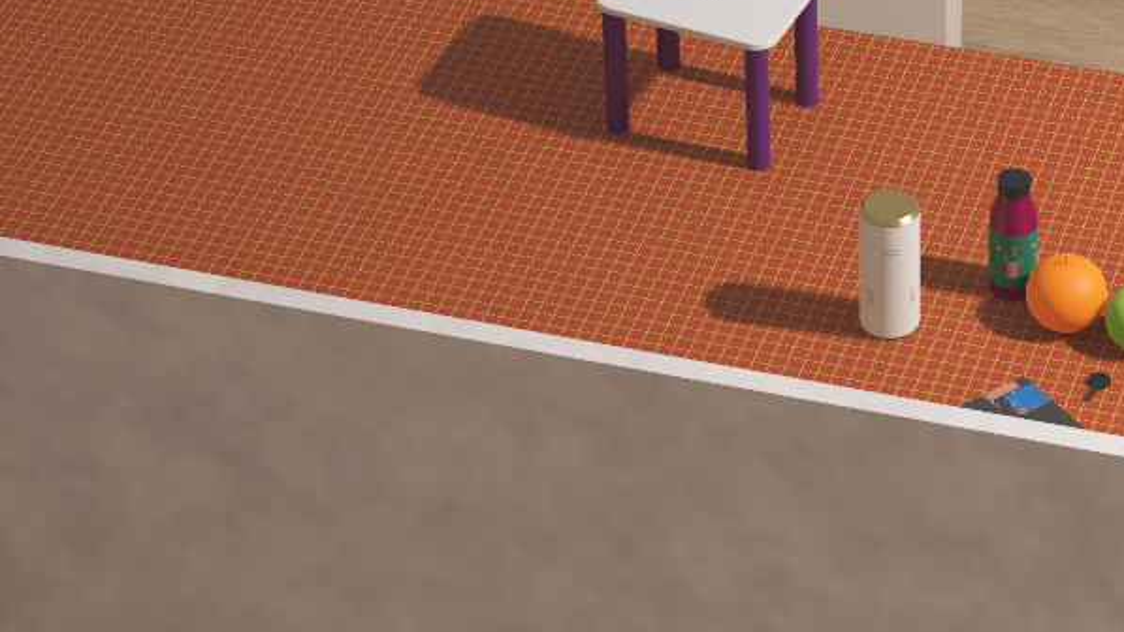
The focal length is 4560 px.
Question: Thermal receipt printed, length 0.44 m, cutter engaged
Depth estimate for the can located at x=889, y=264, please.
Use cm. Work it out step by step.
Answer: True size ≈ 5.1 cm
Endpoints: (861, 263), (919, 263)
Size in pixels = 919 - 861 = 58 px
Depth = focal length · true size / size in pixels = 4560 · 5.1 / 58 = 401.0 cm
